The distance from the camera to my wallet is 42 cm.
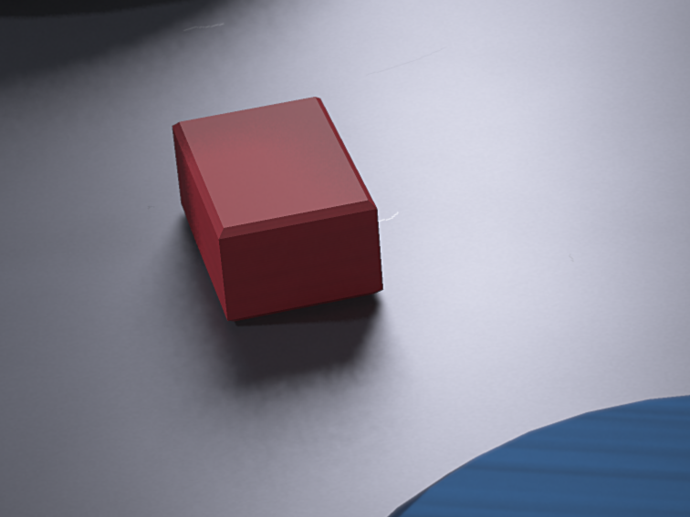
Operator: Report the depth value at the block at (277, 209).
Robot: 45.9 cm.
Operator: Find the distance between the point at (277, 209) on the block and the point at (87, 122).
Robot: 7.7 cm.
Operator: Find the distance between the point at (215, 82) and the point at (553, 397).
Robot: 12.1 cm.
